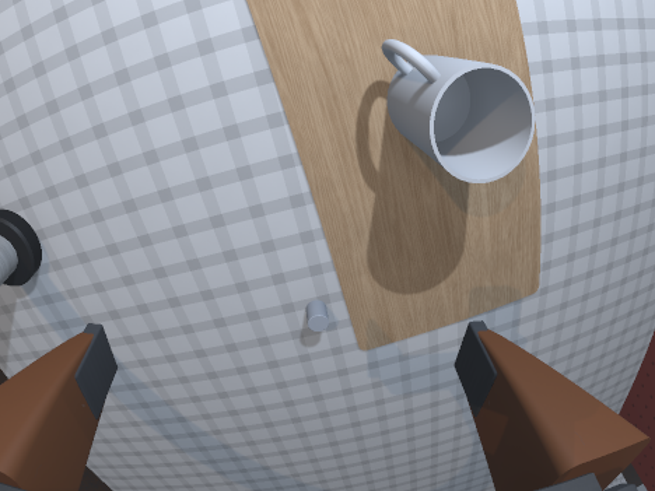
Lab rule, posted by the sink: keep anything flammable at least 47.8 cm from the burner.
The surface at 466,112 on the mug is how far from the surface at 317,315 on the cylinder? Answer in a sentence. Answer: They're about 25 cm apart.
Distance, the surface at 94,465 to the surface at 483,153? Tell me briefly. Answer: Around 76.8 cm, point to point.
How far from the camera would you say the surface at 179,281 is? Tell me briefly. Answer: 41 cm.
